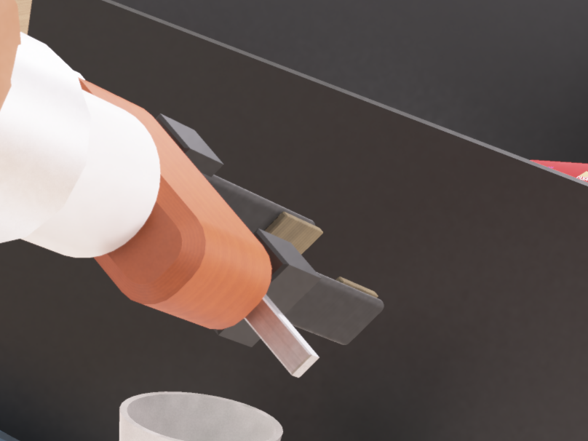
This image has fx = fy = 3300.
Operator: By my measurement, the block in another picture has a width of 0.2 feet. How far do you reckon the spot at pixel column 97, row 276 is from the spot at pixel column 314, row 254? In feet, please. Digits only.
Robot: 0.5
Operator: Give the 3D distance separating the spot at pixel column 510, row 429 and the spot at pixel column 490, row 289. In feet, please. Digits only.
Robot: 0.2
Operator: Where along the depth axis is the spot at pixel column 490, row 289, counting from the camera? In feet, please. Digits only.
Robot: 4.4
